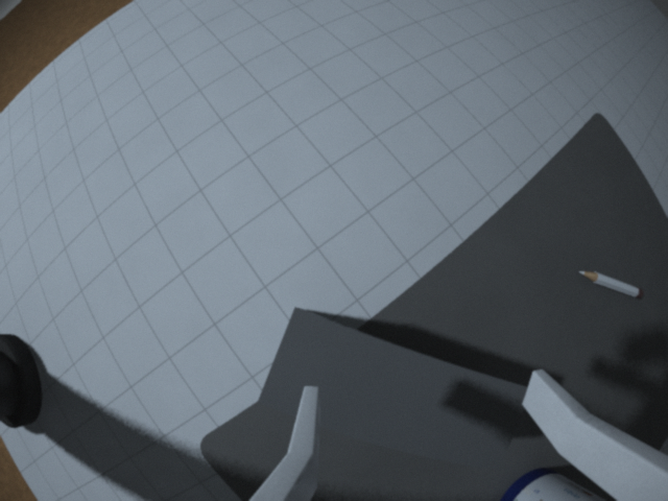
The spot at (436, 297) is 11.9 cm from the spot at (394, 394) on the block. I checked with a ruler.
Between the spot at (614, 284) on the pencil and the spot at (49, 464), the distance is 72.2 cm.
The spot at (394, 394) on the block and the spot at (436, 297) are 11.9 cm apart.
